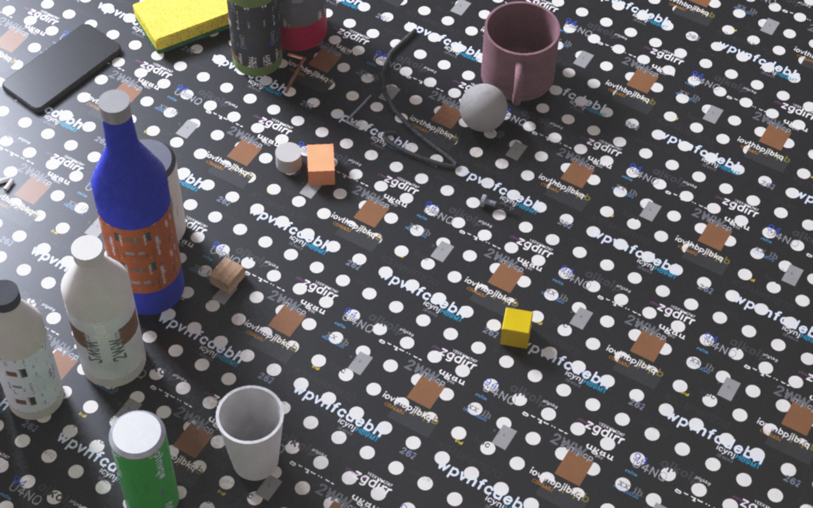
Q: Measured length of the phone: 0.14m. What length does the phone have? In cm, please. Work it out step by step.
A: Actual span = 14.0 cm (from the question)
No estimate is needed, so the answer is 14.0 cm.
